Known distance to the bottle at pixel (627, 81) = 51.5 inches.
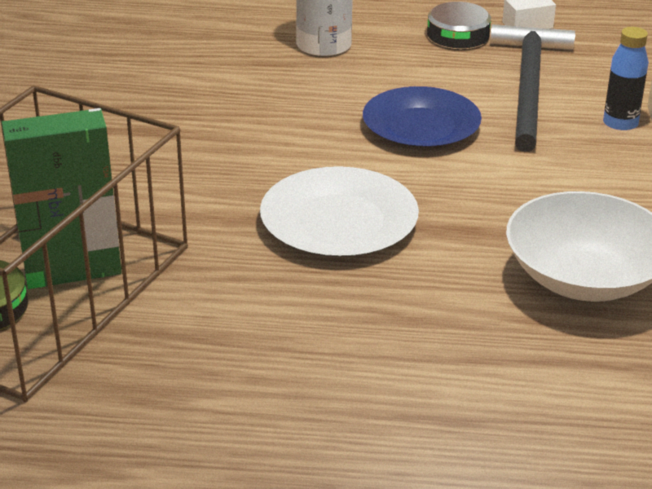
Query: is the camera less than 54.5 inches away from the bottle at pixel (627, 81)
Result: Yes.
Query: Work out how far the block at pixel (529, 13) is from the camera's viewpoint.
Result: ~59.3 inches.
